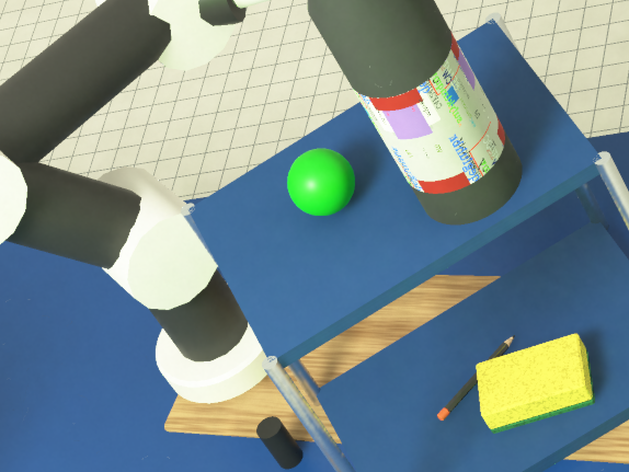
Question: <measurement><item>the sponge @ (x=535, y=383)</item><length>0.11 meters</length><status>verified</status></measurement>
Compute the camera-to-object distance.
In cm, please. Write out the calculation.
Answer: Real size = 11.0 cm (your figure)
Endpoints: (480, 399), (590, 366)
Size in the image = √((590 - 480)² + (399 - 366)²) = 115 px
Focal length ≈ 2470 px
Depth = focal length × real size / size in the image = 2470 × 11.0 / 115 = 236.3 cm
